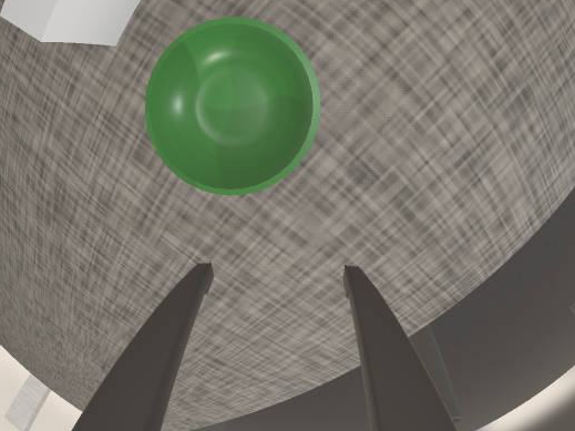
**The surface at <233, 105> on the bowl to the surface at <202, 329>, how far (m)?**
0.177 meters

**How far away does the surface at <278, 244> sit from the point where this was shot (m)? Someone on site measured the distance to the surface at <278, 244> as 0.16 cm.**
That 0.16 cm doesn't fit this picture. I'd estimate 0.16 meters.

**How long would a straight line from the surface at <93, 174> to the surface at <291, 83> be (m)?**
0.142 meters

